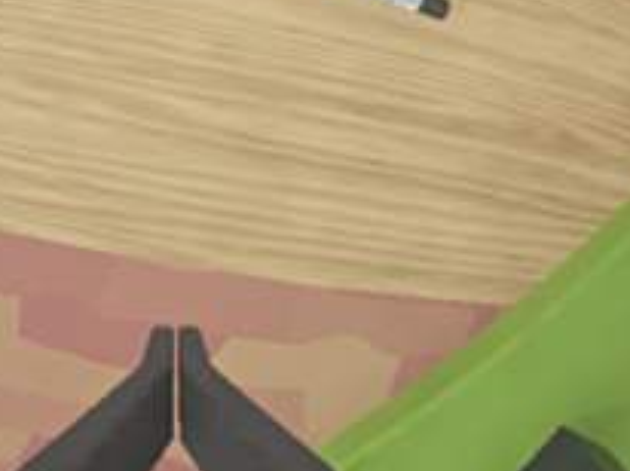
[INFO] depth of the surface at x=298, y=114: 9.6 inches
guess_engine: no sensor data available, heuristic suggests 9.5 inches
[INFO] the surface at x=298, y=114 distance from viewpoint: 9.6 inches
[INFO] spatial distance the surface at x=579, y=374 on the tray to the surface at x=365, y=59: 8.6 inches
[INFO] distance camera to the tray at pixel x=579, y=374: 12.9 inches
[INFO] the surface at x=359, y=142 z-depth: 10 inches
